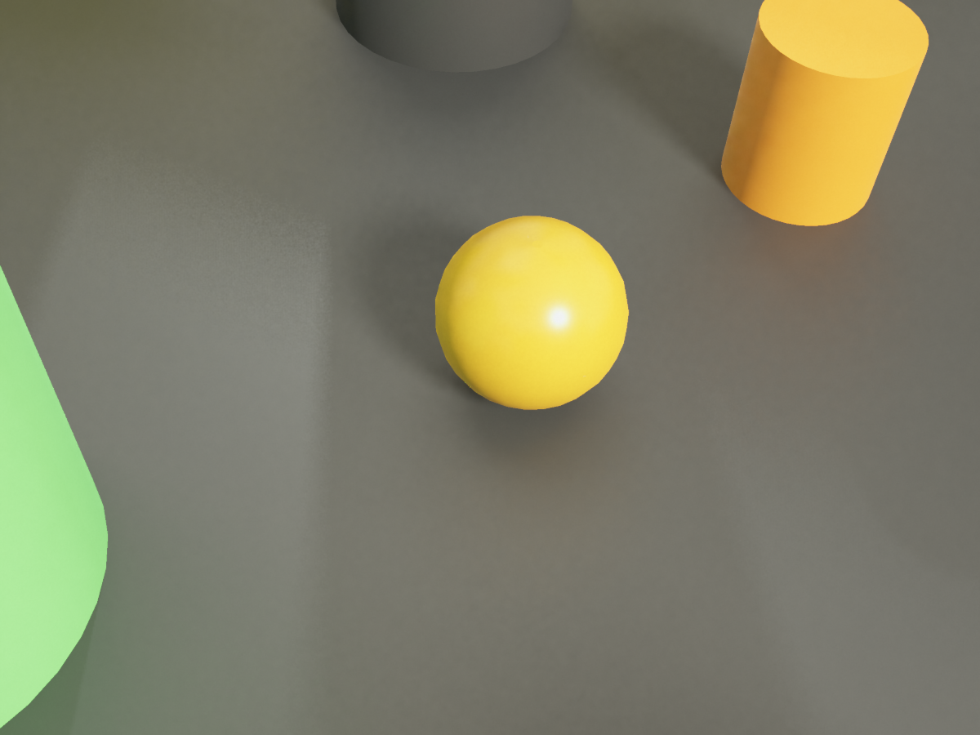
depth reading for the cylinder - 273 millimetres
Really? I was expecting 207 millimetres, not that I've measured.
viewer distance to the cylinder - 273 millimetres
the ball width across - 41 millimetres
